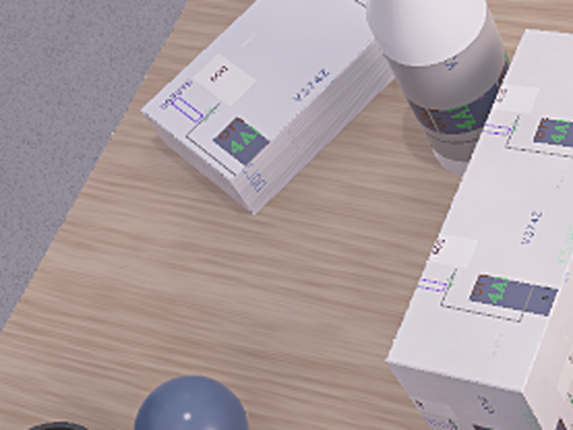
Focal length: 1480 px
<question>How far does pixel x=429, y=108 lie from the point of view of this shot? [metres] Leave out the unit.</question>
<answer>0.743</answer>
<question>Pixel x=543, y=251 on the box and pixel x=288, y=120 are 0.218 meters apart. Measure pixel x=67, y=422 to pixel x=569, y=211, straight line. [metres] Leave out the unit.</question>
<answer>0.293</answer>
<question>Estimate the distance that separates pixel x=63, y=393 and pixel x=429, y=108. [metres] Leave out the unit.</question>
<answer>0.256</answer>
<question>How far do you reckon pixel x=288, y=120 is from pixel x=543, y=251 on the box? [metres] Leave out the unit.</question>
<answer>0.218</answer>
